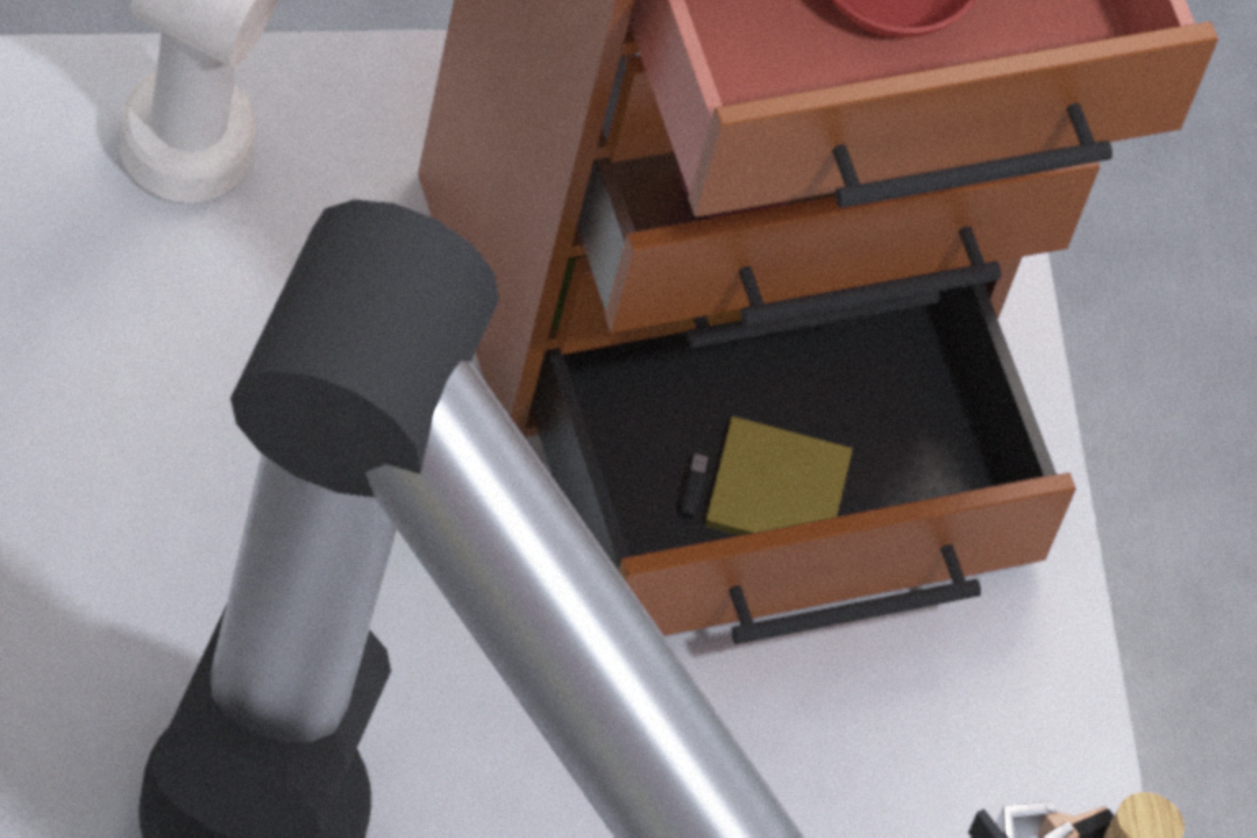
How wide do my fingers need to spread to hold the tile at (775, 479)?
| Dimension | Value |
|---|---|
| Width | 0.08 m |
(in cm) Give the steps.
Physical size = 8.0 cm (as stated)
There's nothing to calculate: the width is 8.0 cm.
